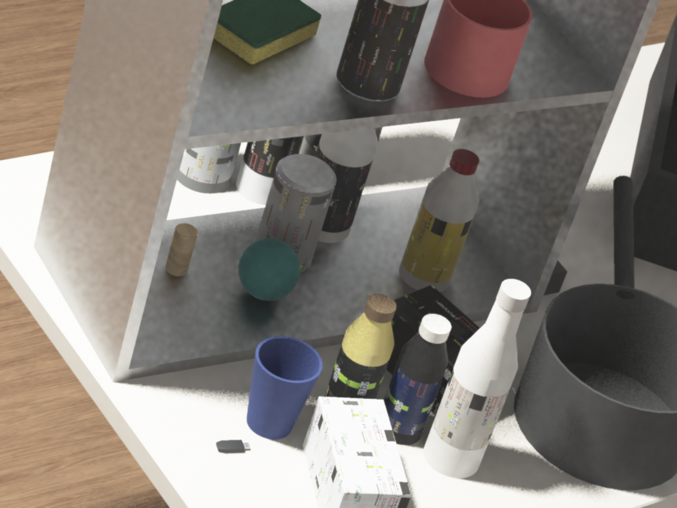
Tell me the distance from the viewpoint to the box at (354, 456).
About 2.22 m
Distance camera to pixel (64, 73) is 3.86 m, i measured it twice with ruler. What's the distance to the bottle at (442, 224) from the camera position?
About 2.48 m
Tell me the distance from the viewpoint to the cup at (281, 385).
About 2.25 m
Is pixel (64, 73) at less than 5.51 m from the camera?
Yes
